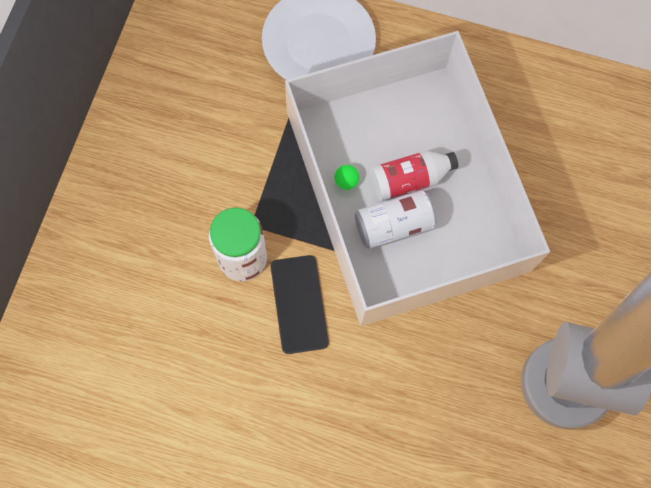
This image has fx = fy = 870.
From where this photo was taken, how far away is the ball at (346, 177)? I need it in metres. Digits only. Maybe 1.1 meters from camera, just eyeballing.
1.44
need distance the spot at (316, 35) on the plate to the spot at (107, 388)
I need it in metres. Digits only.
0.71
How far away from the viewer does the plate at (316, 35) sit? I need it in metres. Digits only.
1.55
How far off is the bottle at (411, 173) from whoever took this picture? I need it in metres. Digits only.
1.42
